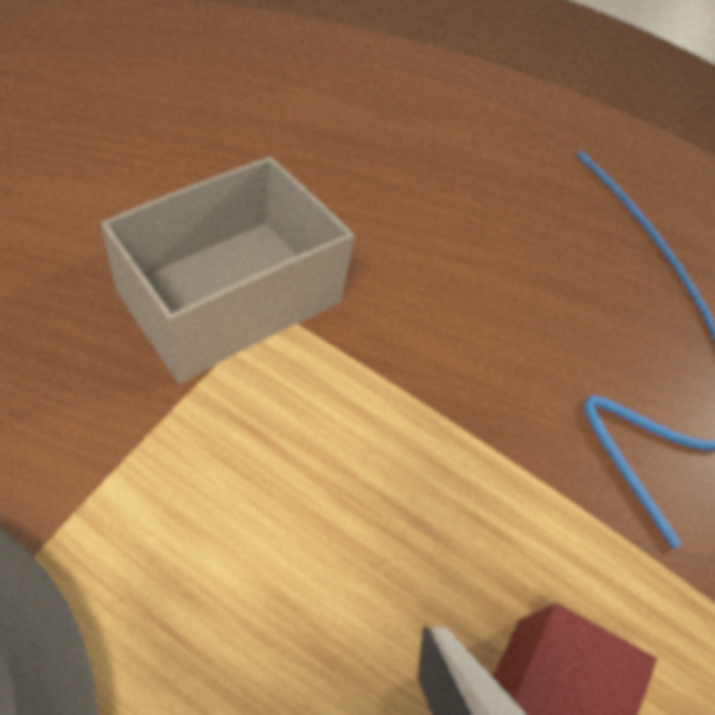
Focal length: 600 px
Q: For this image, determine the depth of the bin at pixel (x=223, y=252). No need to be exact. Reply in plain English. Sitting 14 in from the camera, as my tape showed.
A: 14 in, going by the figure you gave.
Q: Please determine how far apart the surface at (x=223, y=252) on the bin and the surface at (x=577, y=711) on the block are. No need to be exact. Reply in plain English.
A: I get 12 in.
